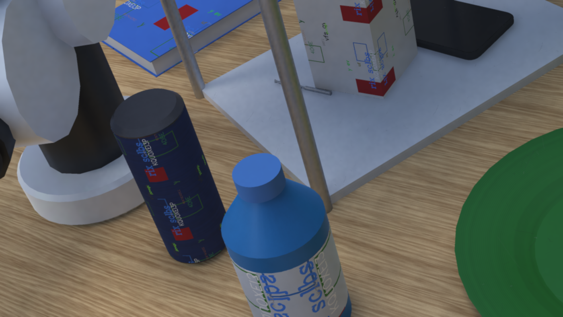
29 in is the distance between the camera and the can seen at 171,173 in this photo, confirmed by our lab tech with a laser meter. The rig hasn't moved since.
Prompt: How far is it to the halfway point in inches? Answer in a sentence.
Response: That comes to 14.5 in.

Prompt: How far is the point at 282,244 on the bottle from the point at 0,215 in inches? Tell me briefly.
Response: 17.5 in

